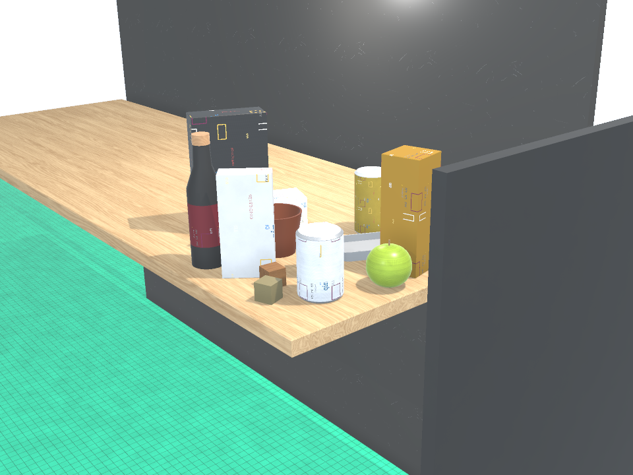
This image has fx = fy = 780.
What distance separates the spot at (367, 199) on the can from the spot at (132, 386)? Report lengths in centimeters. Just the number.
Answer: 138.5
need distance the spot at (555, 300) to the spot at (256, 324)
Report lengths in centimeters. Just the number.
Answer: 43.4
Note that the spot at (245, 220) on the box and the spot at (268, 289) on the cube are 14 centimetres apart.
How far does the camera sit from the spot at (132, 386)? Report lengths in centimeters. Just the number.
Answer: 261.5
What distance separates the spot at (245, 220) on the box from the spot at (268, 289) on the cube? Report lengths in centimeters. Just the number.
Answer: 14
